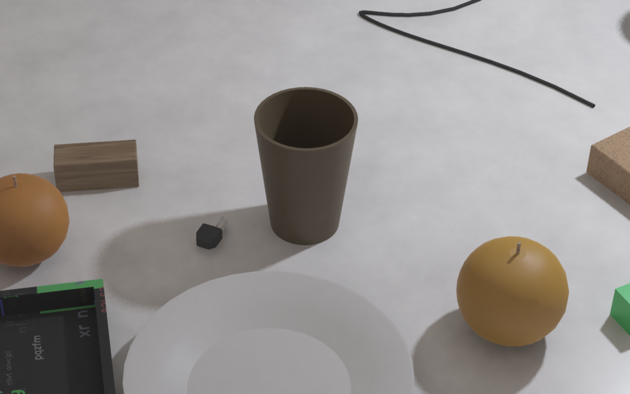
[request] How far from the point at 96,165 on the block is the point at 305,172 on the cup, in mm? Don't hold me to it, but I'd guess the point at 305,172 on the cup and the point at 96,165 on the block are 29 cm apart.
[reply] 197 millimetres
